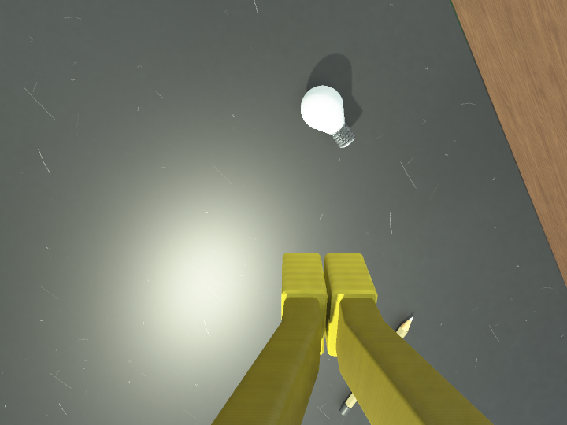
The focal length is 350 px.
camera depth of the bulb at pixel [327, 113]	23 cm
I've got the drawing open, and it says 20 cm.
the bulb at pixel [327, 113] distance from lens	20 cm
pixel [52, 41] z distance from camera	21 cm
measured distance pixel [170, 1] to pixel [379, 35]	12 cm
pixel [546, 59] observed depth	88 cm
